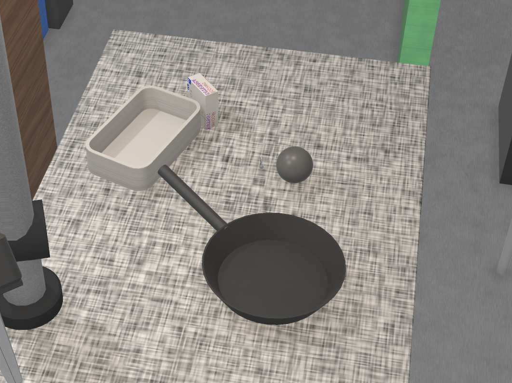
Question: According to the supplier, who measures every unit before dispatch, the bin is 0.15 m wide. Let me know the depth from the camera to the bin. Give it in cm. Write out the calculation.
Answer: Actual size = 15.0 cm (given)
Edge pixels: (115, 111), (172, 162)
Size in the image = sqrt((172 - 115)^2 + (162 - 111)^2) = 76 px
Focal length: about 1020 px
Distance = focal length * actual size / size in the image = 1020 * 15.0 / 76 = 201.3 cm
